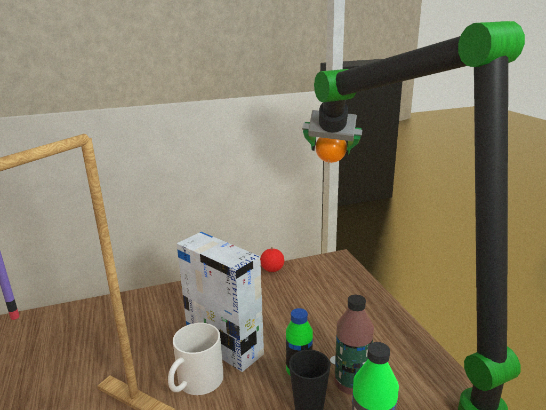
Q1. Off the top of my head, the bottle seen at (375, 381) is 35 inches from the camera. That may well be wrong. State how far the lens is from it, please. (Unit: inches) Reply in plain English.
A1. The distance from the camera to the bottle seen at (375, 381) is 25 inches.

